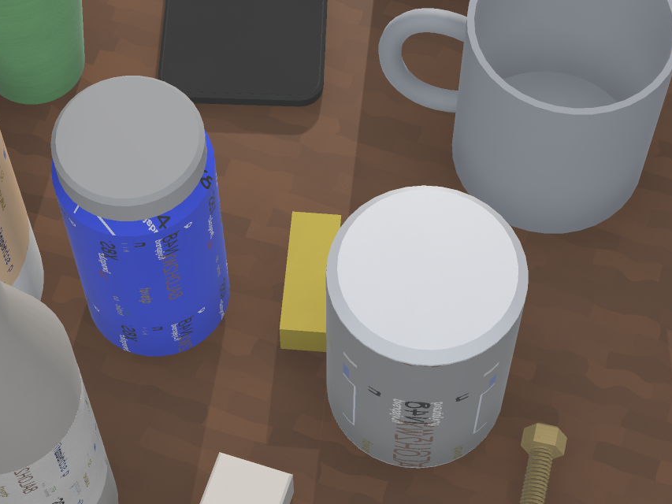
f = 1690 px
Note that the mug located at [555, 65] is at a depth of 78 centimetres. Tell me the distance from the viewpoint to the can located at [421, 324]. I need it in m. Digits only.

0.605

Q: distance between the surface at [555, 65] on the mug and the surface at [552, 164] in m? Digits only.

0.097

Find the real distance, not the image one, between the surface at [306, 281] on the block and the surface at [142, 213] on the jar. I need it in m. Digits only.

0.122

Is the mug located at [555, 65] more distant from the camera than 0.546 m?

Yes.

